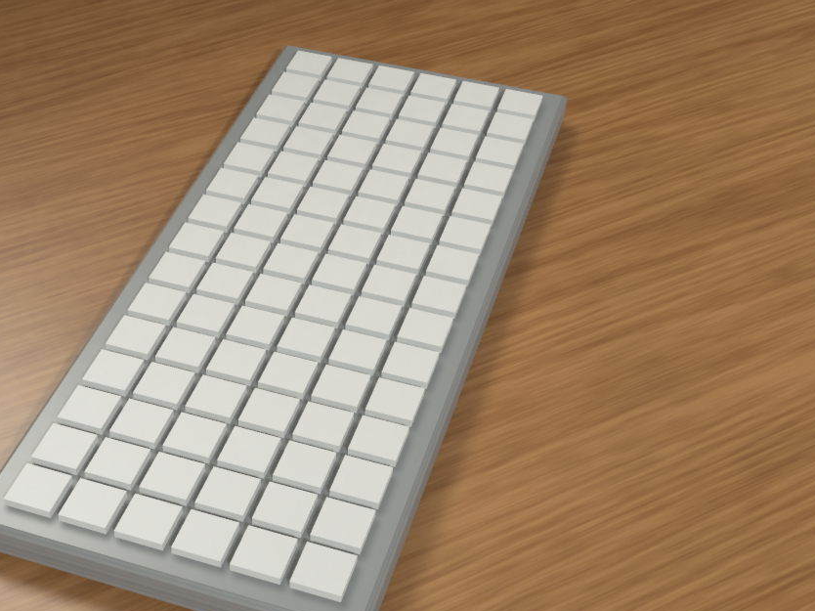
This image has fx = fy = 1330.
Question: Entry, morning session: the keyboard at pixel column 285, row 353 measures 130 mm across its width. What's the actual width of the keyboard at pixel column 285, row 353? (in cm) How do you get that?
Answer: True span = 13.0 cm (from the question)
So the width is 13.0 cm.
